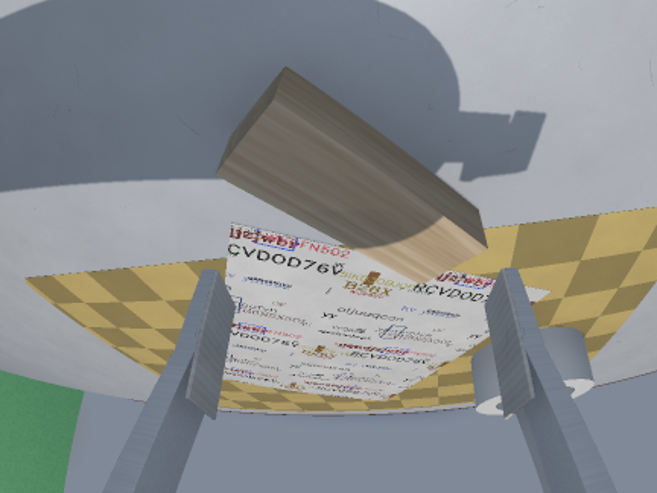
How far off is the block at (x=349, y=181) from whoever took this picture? 13.5 centimeters.
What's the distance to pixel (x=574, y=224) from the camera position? 17.8 centimeters.
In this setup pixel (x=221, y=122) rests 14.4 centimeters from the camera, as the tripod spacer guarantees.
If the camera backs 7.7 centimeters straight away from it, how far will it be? 22.1 centimeters.
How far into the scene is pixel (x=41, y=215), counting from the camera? 19.9 centimeters.
